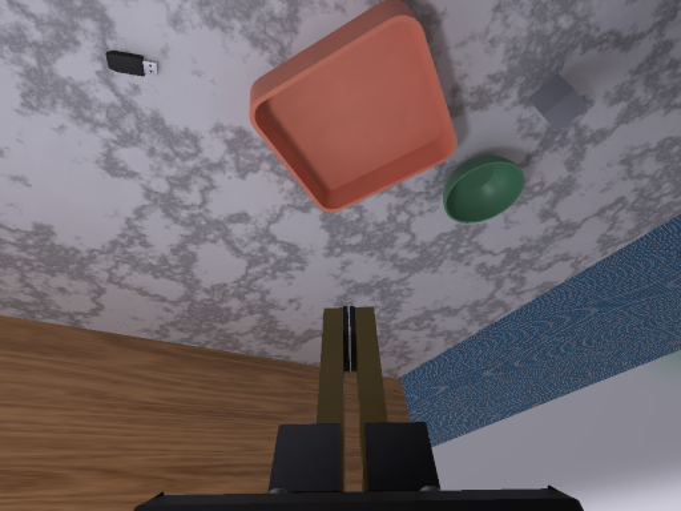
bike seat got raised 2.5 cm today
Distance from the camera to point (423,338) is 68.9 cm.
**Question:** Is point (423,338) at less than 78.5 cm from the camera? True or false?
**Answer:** True

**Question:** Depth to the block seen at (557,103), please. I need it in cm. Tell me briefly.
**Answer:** 31.3 cm from the camera.

